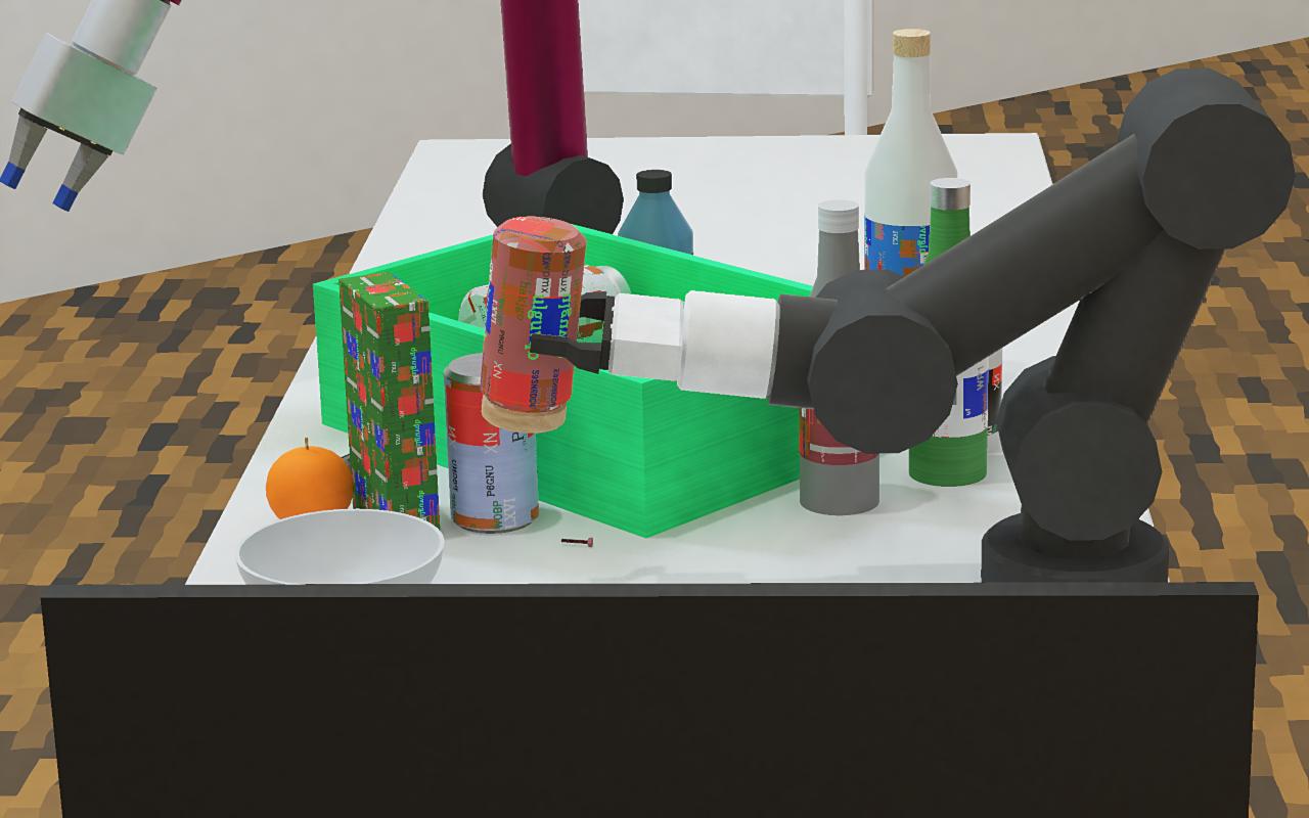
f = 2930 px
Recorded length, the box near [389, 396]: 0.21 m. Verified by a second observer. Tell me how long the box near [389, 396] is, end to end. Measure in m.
0.21 m
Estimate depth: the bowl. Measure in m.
~2.49 m
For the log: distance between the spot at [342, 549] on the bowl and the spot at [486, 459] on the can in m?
~0.16 m
